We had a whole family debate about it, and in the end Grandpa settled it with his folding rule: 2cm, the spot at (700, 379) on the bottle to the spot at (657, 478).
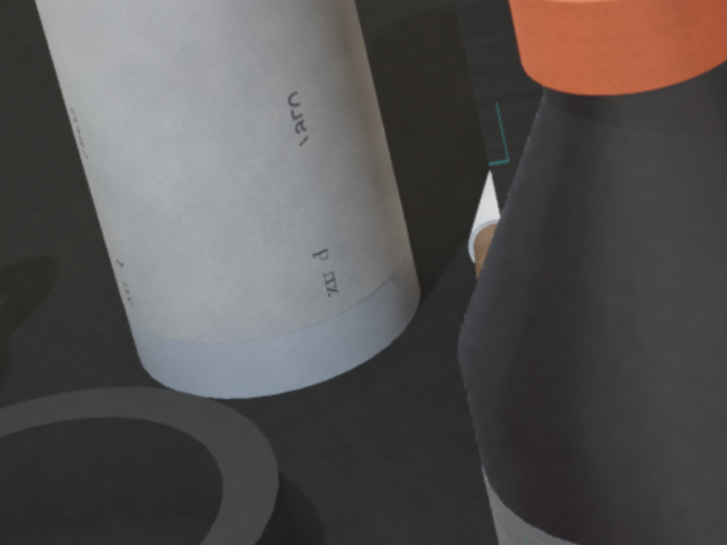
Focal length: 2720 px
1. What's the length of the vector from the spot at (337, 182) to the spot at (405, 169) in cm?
13.6cm
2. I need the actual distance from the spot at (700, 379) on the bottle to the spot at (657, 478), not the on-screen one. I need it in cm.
2cm
